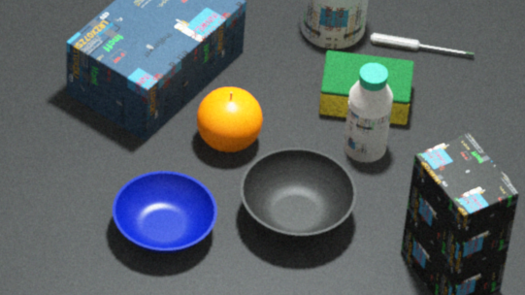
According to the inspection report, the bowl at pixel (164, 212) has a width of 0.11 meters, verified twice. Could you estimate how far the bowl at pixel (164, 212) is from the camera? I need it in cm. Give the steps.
Real size = 11.0 cm (from the question)
Endpoints: (113, 212), (216, 212)
Size in pixels = 216 − 113 = 103 px
Focal length ≈ 2600 px
Depth = focal length × real size / size in pixels = 2600 × 11.0 / 103 = 277.7 cm
